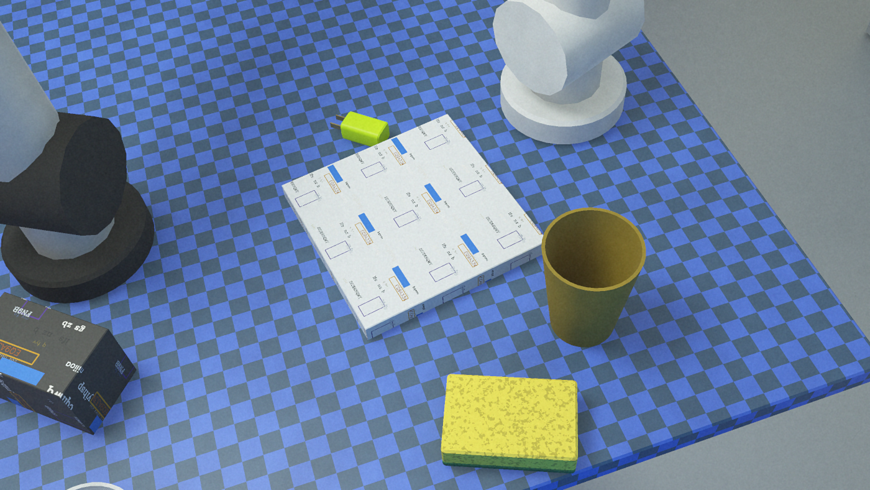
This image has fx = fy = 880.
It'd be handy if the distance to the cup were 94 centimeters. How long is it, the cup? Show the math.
Distance: about 76.3 cm
Edges: (554, 332), (611, 210)
Size in pixels = sqrt((611 - 554)^2 + (332 - 210)^2) = 135 px
True size = distance * size in pixels / focal length = 76.3 * 135 / 880 = 11.7 cm
